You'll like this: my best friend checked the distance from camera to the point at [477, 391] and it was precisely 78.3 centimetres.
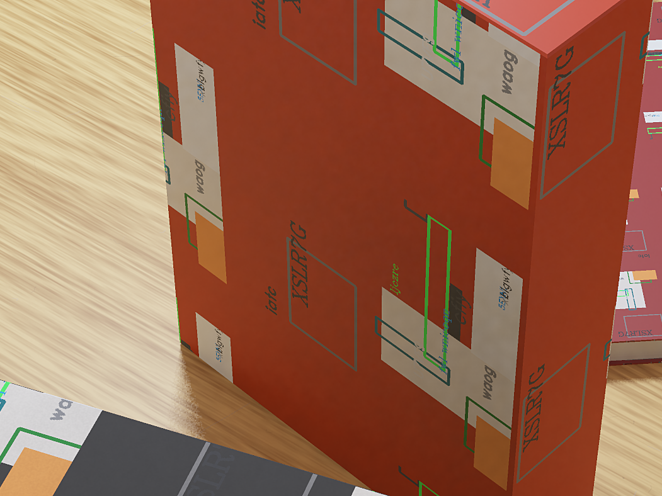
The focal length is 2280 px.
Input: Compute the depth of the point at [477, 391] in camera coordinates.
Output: In camera coordinates, the point at [477, 391] has a depth of 78.3 centimetres.
